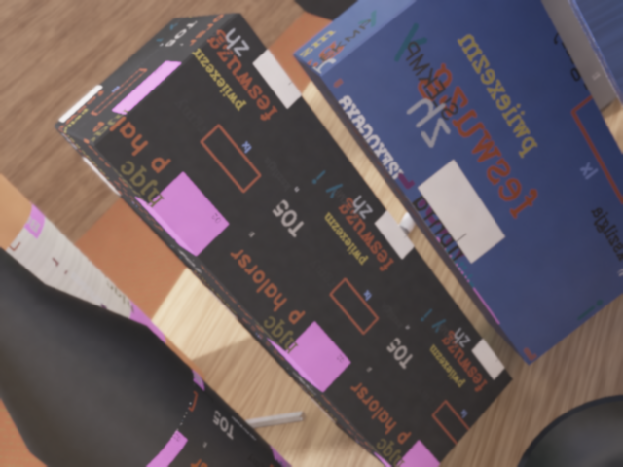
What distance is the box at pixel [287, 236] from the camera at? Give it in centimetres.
30.5 centimeters.

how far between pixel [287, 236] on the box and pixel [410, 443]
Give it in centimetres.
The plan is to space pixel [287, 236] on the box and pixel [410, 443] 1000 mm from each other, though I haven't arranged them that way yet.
11.3 centimeters.

